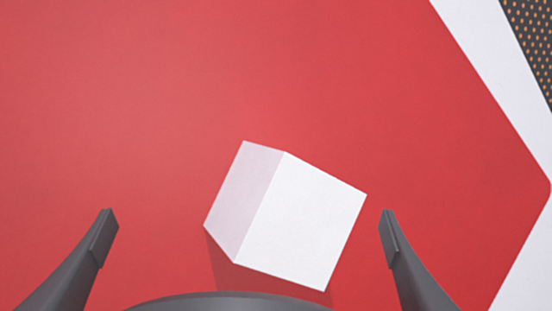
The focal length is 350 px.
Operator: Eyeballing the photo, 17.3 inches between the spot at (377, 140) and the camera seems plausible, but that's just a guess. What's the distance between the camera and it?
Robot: 9.1 inches
